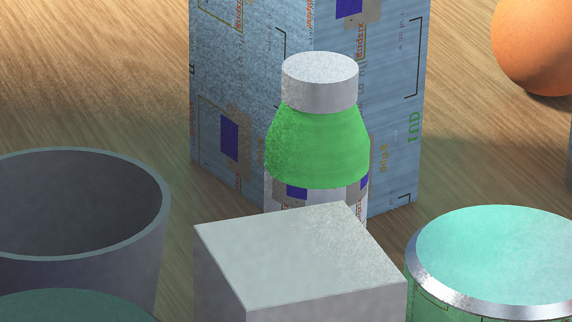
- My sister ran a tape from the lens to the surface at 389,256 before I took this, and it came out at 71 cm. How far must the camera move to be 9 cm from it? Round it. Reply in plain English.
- Going by the figure you gave, it's 62 cm.
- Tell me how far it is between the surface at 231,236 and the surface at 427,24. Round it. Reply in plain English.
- It comes to 16 cm.
